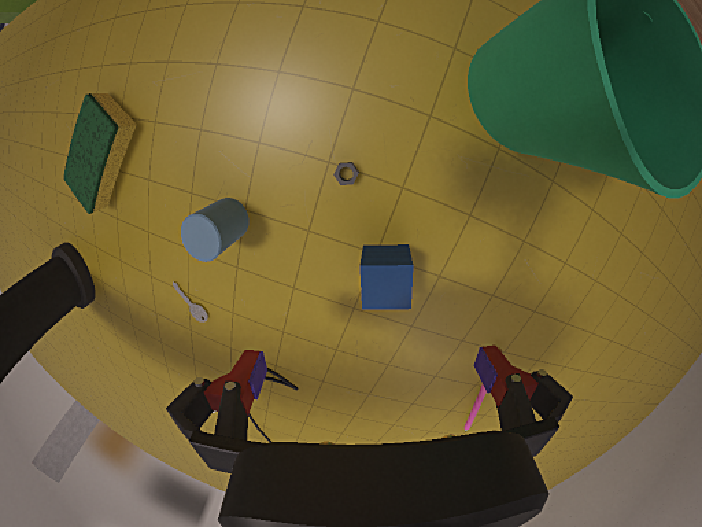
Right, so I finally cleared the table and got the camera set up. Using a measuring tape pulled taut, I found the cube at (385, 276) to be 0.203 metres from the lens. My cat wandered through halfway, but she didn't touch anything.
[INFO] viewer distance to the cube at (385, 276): 0.203 metres.
